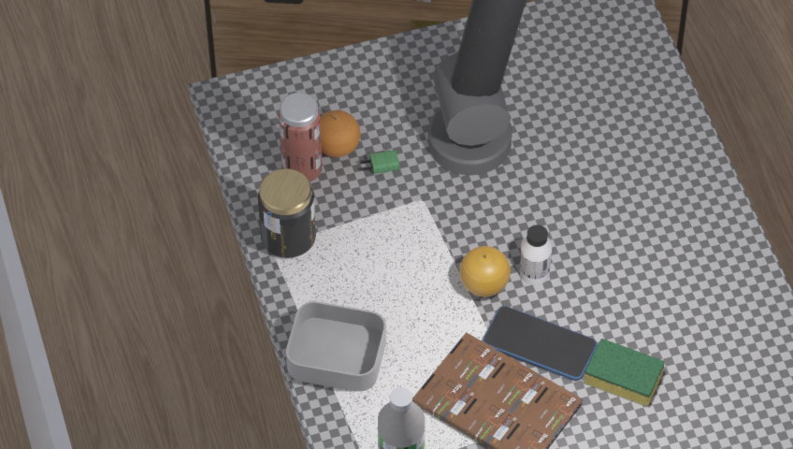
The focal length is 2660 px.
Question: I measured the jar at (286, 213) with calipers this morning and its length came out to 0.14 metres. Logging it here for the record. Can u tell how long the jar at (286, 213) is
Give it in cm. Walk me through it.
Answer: Actual size ≈ 14.0 cm, as given
So the length is 14.0 cm.
